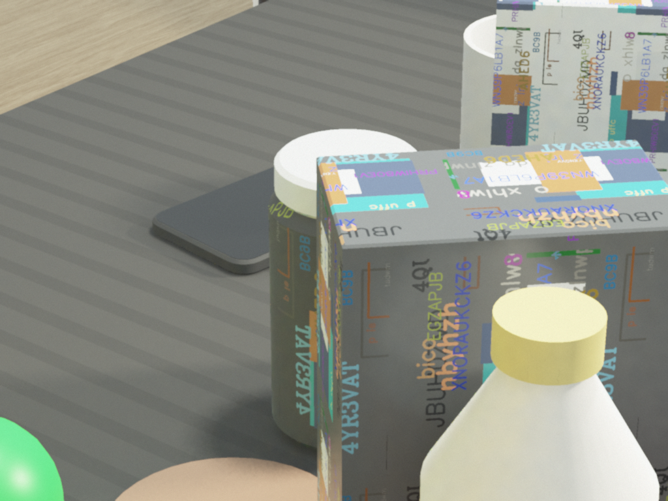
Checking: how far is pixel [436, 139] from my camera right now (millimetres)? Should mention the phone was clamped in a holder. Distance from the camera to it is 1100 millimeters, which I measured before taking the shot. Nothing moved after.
1100

